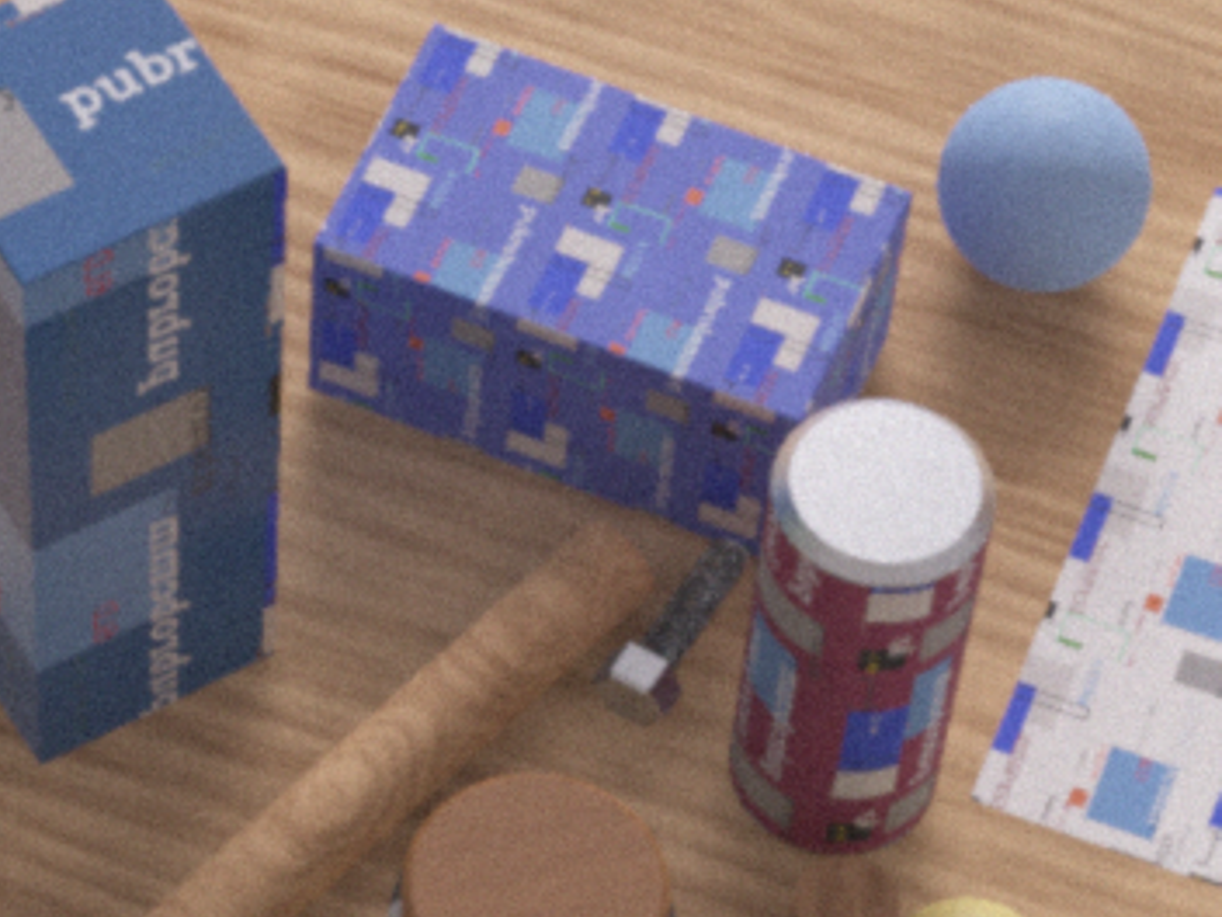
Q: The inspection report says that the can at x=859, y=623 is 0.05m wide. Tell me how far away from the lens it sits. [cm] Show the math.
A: Actual size = 5.0 cm (from the question)
Endpoints: (753, 606), (964, 648)
Apparent size = √((964 − 753)² + (648 − 606)²) = 215 px
Focal length ≈ 5750 px
Distance = focal length × actual size ÷ apparent size = 5750 × 5.0 ÷ 215 = 133.7 cm
